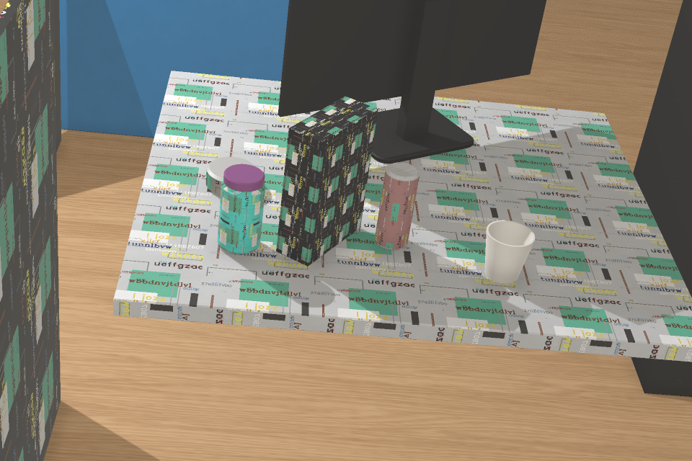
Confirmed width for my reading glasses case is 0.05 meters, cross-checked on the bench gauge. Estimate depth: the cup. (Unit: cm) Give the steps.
Actual size ≈ 6.4 cm
Endpoints: (486, 251), (528, 253)
Apparent size = √((528 - 486)² + (253 - 251)²) = 42 px
Focal length ≈ 1150 px
Distance from the camera = focal length · actual size / apparent size = 1150 · 6.4 / 42 = 175.2 cm
